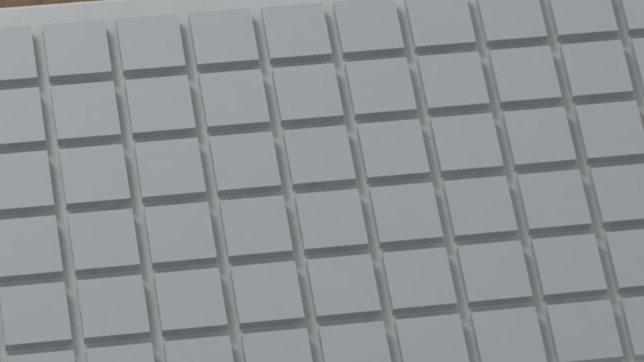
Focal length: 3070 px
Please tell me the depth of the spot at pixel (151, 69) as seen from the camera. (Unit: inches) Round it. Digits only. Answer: 31
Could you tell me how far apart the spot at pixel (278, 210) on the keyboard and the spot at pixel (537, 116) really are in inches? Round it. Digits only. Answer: 3
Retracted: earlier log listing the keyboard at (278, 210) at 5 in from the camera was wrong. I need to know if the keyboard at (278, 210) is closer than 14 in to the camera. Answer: Nope
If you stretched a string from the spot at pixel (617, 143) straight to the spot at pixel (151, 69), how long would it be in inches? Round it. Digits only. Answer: 5
